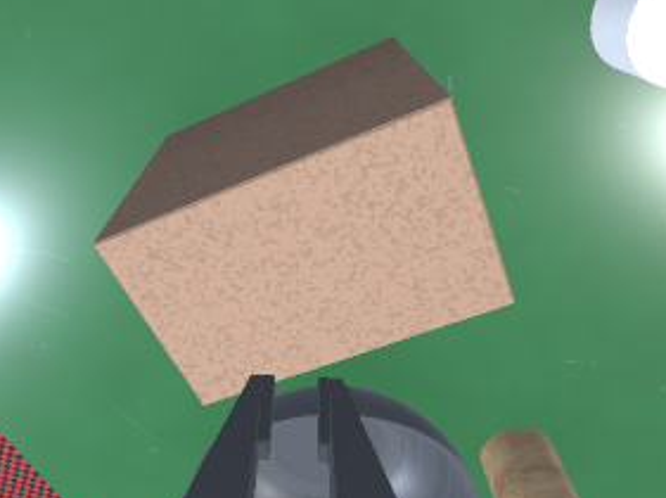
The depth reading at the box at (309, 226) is 15.1 centimetres.
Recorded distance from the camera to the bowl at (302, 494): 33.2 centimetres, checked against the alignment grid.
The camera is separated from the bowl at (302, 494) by 33.2 centimetres.
